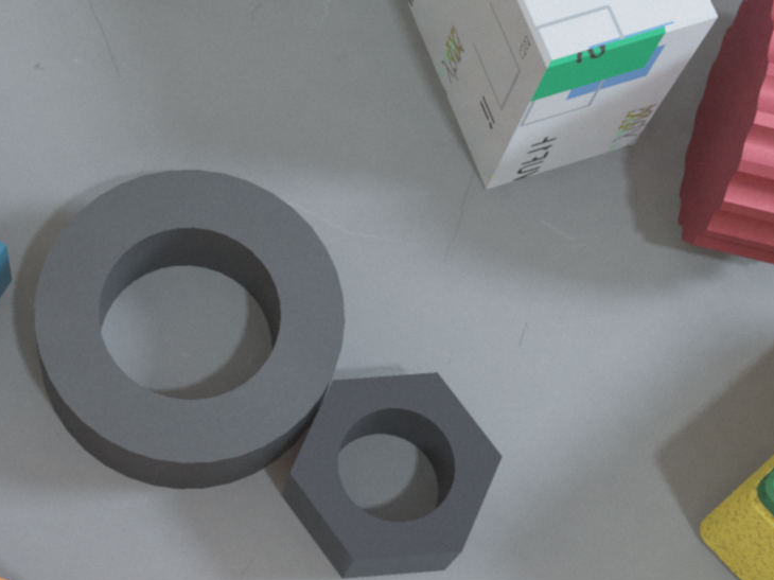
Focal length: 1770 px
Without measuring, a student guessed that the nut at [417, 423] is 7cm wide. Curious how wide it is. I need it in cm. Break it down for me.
Depth: about 30.4 cm
Endpoints: (305, 439), (478, 513)
Size in pixels = sqrt((478 - 305)^2 + (513 - 439)^2) = 188 px
Actual size = depth * size in pixels / focal length = 30.4 * 188 / 1770 = 3.2 cm
